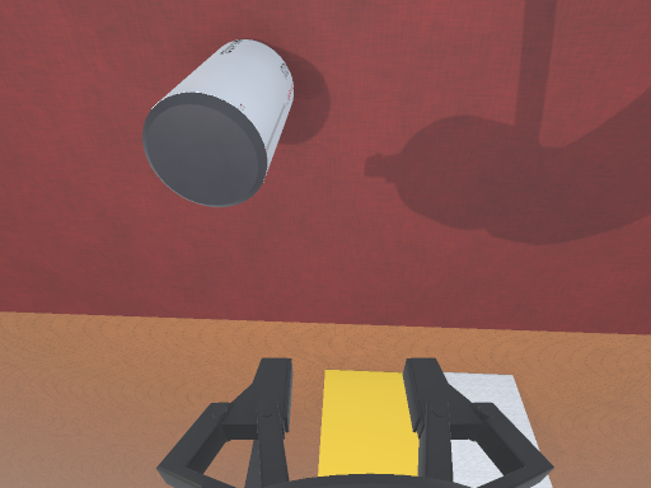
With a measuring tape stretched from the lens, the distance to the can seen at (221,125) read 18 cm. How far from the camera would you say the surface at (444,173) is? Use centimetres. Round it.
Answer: The camera is 32 cm from the surface at (444,173).
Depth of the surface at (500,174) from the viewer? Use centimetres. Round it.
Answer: 32 cm from the camera.
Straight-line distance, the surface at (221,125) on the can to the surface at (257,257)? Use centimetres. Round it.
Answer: It comes to 23 cm.
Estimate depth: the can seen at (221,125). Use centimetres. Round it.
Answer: You said it's 18 cm.
